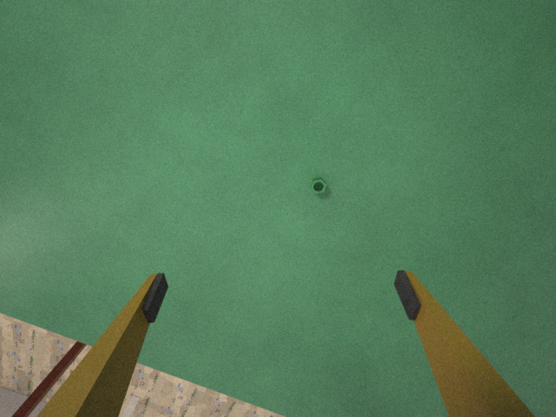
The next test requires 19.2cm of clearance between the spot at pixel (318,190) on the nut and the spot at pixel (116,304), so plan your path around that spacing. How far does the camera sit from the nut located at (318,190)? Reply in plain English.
The camera is 20.4cm from the nut located at (318,190).
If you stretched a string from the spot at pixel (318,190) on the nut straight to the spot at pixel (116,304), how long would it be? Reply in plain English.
About 21.4cm apart.
